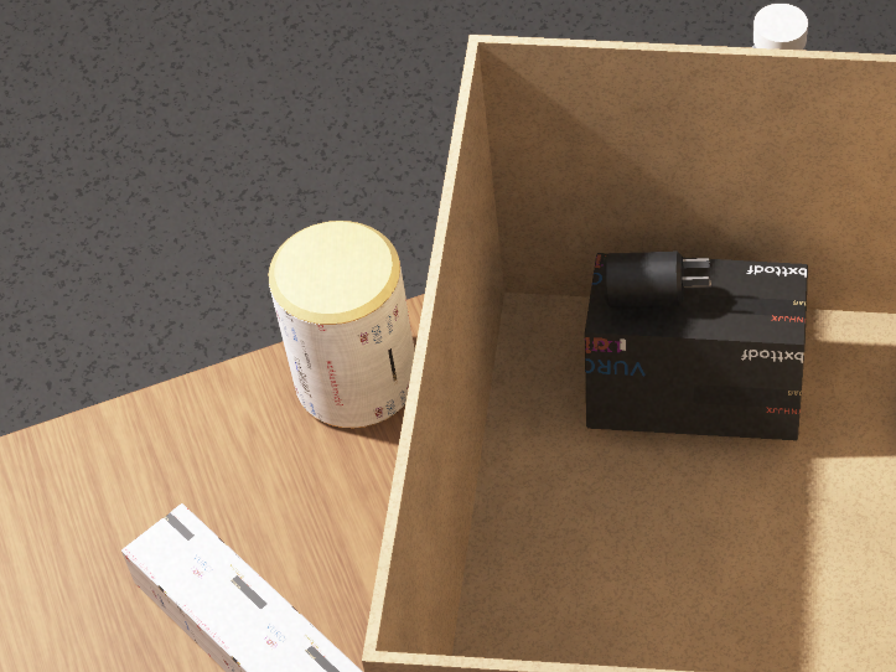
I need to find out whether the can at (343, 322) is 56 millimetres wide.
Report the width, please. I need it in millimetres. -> 72 mm
